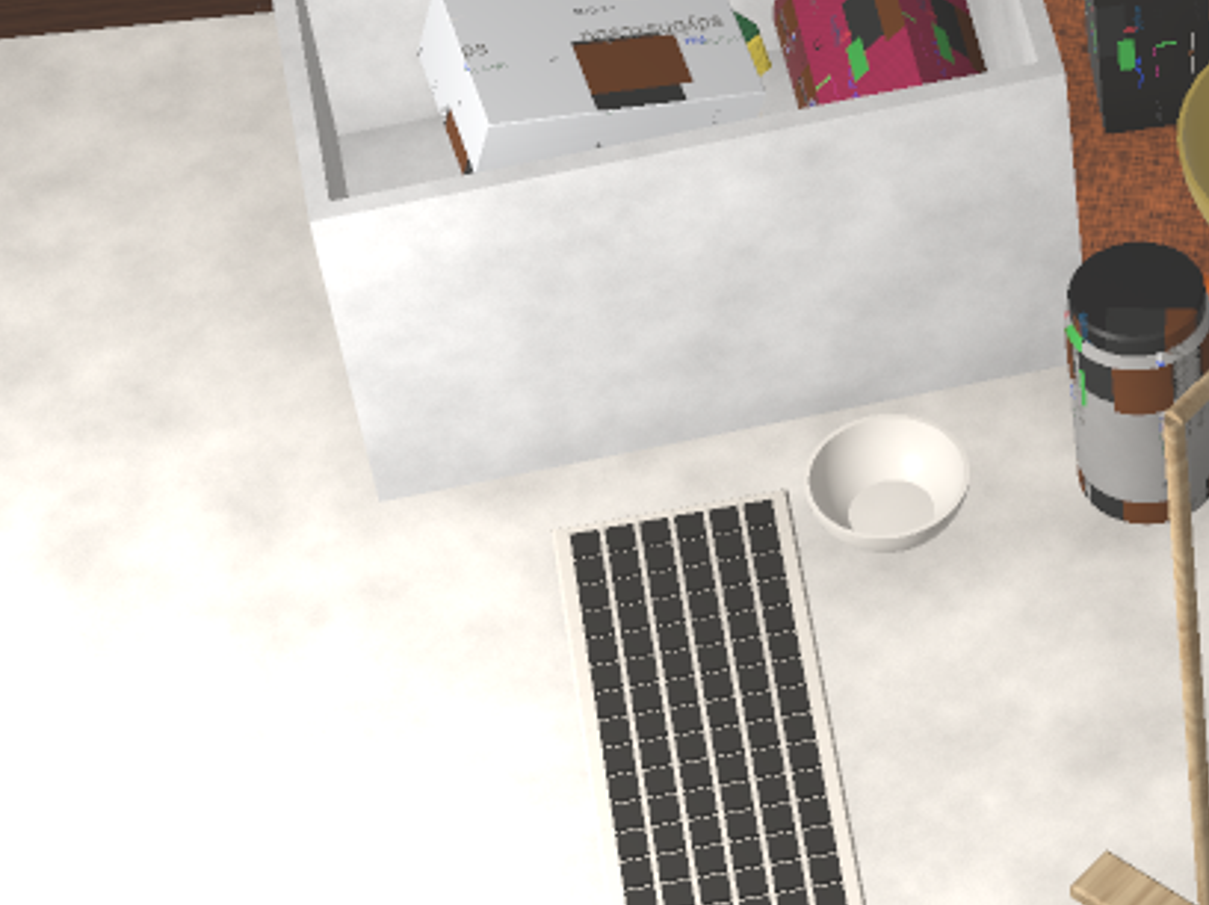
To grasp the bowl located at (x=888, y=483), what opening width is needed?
0.09 metres
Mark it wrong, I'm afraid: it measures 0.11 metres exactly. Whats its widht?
0.11 metres
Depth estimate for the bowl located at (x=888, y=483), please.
3.59 metres
